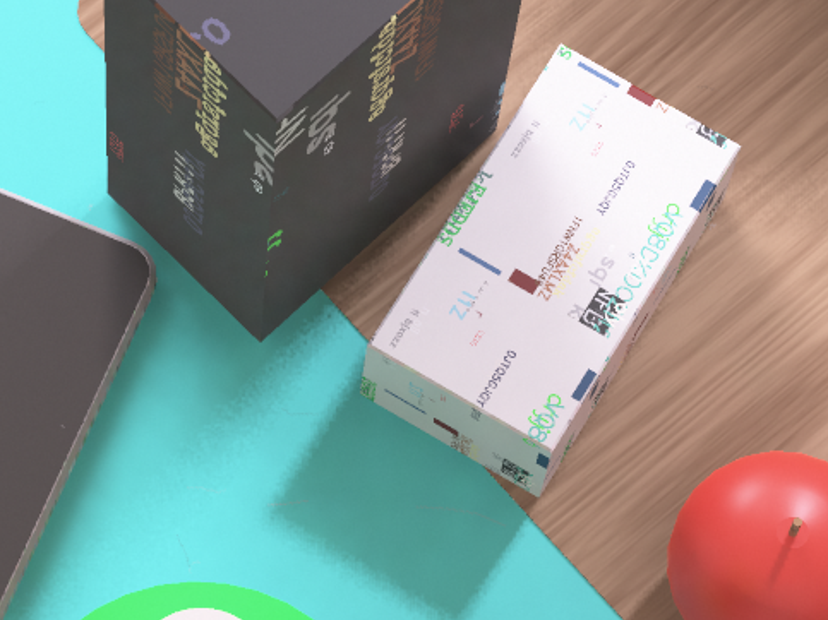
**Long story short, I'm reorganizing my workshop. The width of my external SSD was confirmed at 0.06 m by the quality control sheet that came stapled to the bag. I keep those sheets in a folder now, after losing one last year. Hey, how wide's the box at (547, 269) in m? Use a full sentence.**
The box at (547, 269) measures 0.06 m across.

